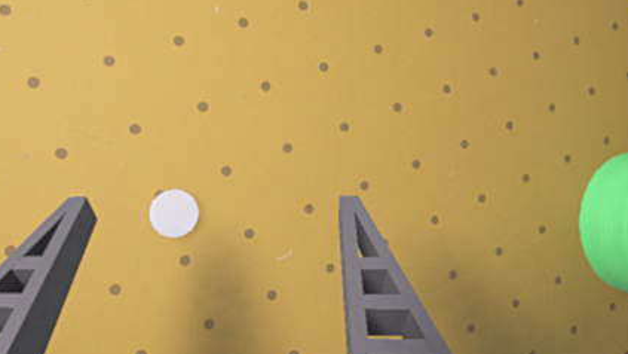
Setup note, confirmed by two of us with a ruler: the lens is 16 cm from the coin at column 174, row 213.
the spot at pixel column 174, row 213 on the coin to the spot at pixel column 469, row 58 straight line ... 13.7 cm.
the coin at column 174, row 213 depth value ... 16 cm.
